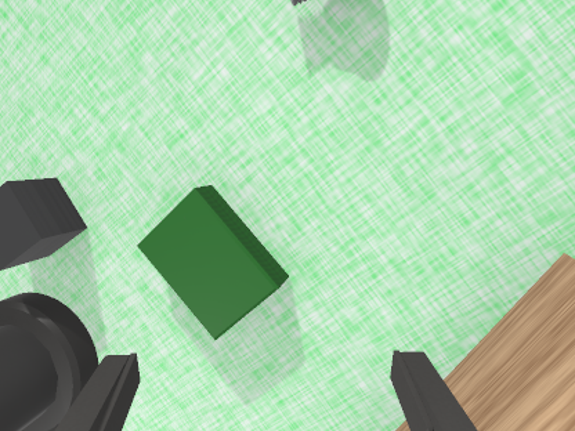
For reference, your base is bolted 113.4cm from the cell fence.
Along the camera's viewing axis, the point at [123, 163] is 24.6cm out.
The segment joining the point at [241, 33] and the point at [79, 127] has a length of 11.1cm.
